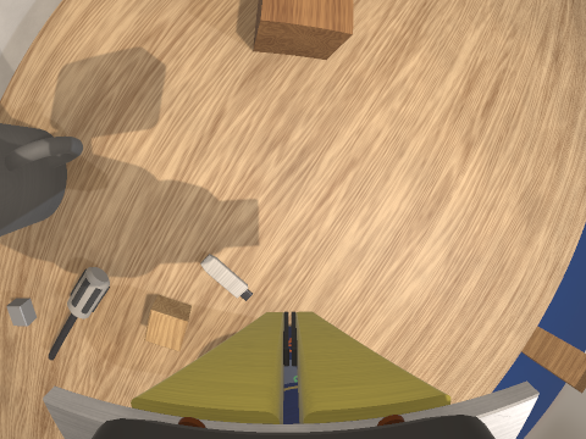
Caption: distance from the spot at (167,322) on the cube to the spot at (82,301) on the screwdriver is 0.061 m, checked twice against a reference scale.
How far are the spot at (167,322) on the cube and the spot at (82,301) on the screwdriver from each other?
0.061 m.
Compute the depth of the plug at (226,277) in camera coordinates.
0.186 m.
